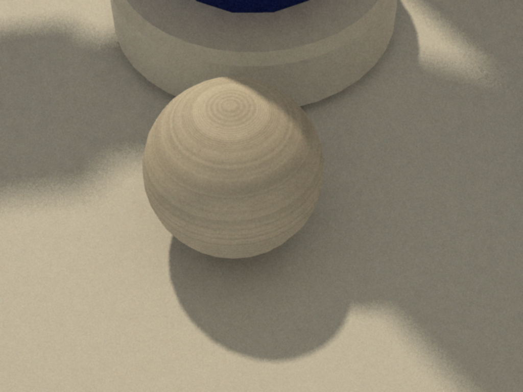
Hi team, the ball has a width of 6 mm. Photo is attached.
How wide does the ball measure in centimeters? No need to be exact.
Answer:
It looks closer to 6 centimetres, so I'd double-check that 6 mm.
